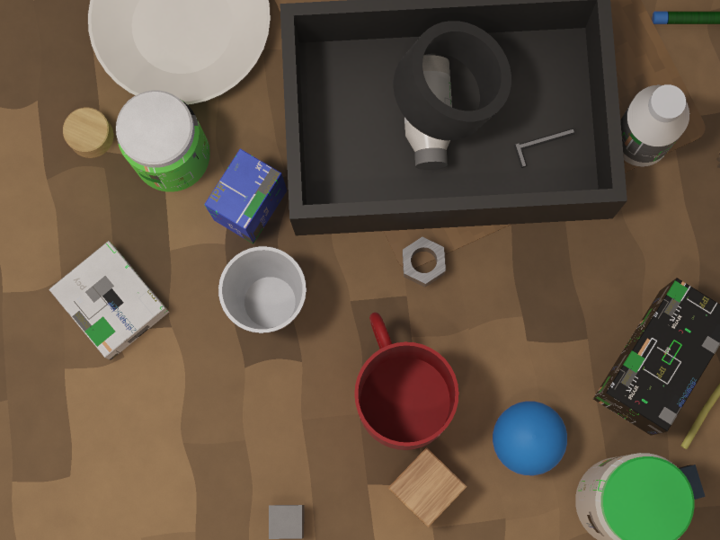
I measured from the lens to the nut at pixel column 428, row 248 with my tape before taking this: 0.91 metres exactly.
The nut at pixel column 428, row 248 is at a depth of 0.91 metres.
